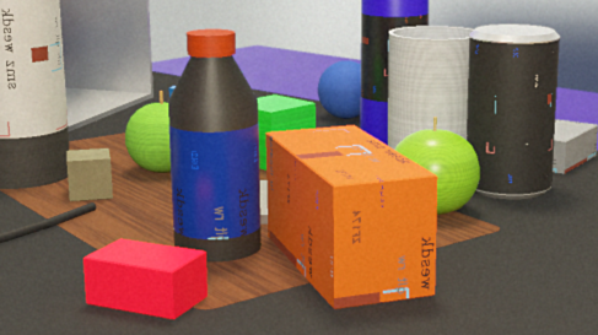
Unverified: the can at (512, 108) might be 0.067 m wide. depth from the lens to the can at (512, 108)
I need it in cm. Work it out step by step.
Physical size ≈ 6.4 cm
Edge pixels: (466, 110), (555, 113)
Size in pixels = sqrt((555 - 466)^2 + (113 - 110)^2) = 89 px
Focal length ≈ 1100 px
Distance from the camera = focal length * physical size / size in pixels = 1100 * 6.4 / 89 = 79.1 cm
